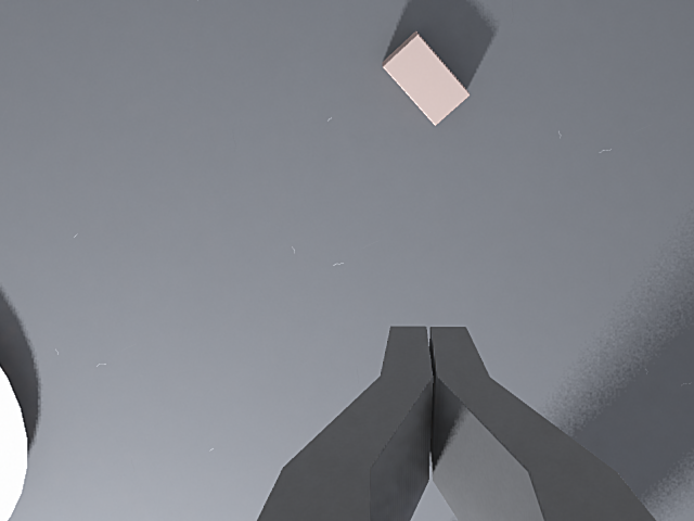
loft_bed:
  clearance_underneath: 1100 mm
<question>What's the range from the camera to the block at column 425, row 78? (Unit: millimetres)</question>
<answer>401 mm</answer>
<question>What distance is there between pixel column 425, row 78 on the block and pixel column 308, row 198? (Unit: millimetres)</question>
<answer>95 mm</answer>
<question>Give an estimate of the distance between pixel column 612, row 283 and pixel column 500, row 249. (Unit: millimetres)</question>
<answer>71 mm</answer>
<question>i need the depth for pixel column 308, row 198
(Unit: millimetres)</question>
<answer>443 mm</answer>
